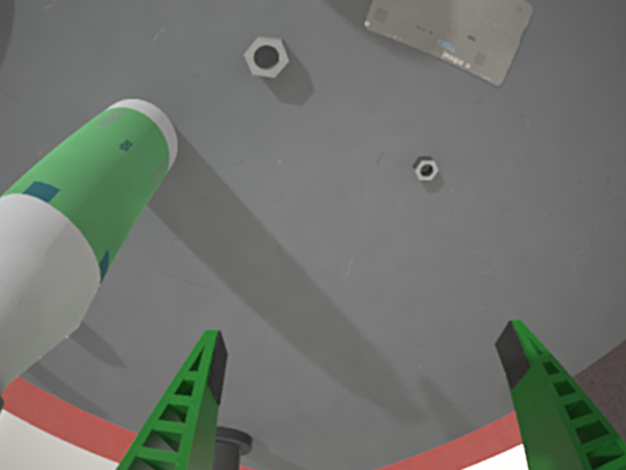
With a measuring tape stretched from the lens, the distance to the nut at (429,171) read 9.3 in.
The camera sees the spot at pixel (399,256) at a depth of 11.3 in.
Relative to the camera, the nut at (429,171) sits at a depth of 9.3 in.
